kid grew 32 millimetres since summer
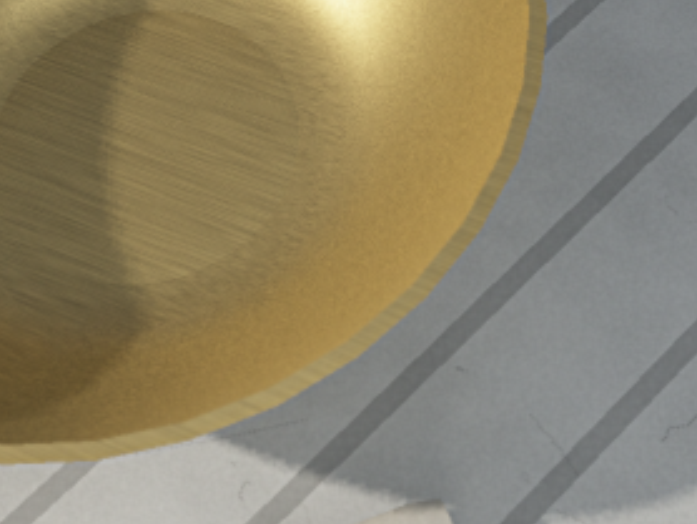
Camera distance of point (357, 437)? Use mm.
190
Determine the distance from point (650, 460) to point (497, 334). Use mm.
38
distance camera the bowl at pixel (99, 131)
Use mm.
217
